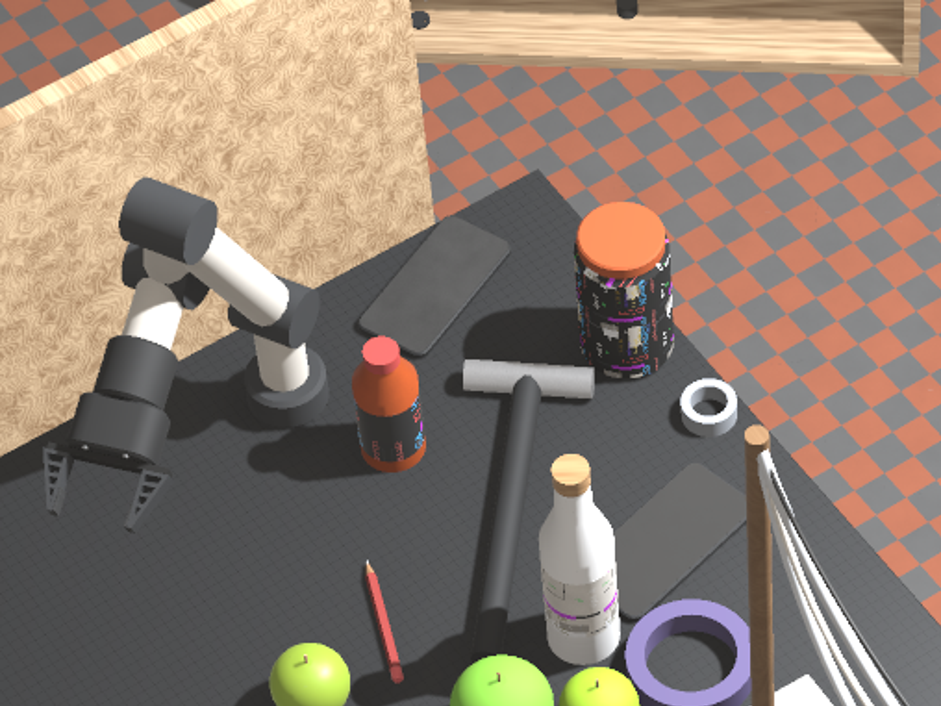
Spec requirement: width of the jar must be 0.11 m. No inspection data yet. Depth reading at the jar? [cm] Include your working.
True size ~ 8.1 cm
Edge pixels: (576, 292), (672, 287)
Size in pixels = sqrt((672 - 576)**2 + (292 - 287)**2) = 96 px
Focal length ~ 4520 px
Distance from the camera = focal length * true size / size in pixels = 4520 * 8.1 / 96 = 381.4 cm
